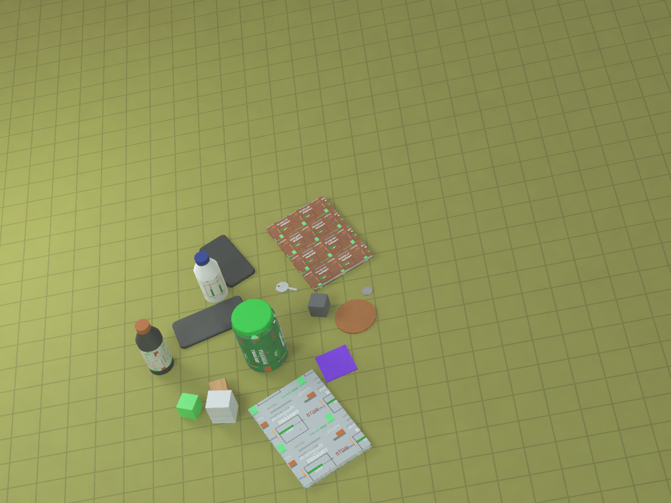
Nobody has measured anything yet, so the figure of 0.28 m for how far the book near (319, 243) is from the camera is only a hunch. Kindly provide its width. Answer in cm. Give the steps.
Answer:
Depth ≈ 306.5 cm
Edges: (293, 263), (345, 222)
Span in pixels = √((345 − 293)² + (263 − 222)²) = 66 px
Focal length ≈ 1420 px
Actual span = depth × span in pixels / focal length = 306.5 × 66 / 1420 = 14.2 cm
